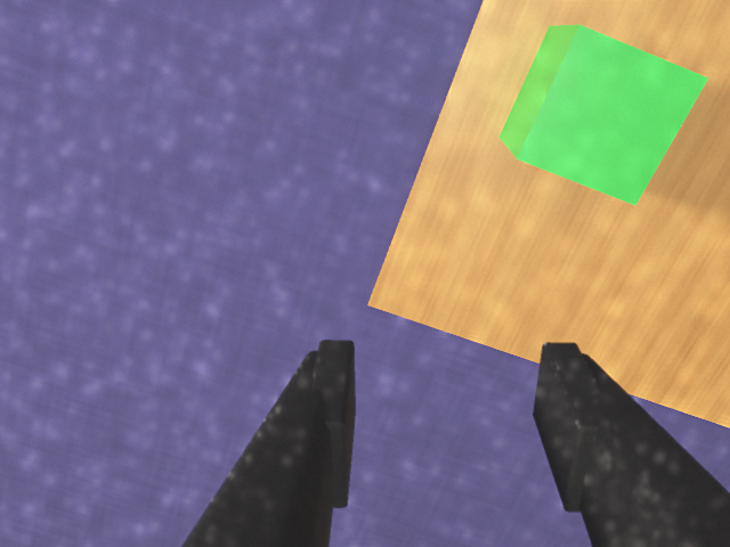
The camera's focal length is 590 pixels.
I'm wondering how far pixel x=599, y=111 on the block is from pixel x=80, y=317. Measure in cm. 21.7
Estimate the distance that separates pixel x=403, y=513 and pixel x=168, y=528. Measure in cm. 11.8
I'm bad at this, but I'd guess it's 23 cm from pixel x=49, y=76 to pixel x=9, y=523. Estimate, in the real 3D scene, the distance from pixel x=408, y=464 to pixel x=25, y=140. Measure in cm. 20.8
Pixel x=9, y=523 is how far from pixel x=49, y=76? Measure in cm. 22.8
